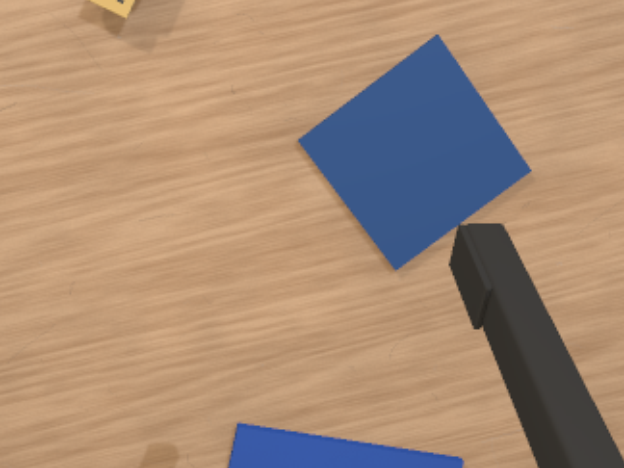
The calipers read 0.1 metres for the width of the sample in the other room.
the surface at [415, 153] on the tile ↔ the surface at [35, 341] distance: 0.146 metres
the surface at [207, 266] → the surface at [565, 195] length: 0.127 metres
